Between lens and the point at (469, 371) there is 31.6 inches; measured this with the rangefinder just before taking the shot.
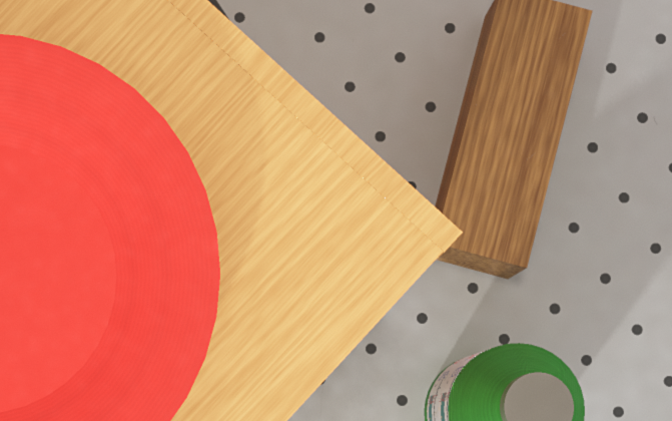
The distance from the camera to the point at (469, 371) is 31.6 inches.
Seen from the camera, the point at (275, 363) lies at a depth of 23.8 inches.
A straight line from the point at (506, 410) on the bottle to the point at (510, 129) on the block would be 7.4 inches long.
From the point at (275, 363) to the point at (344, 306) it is 1.2 inches.
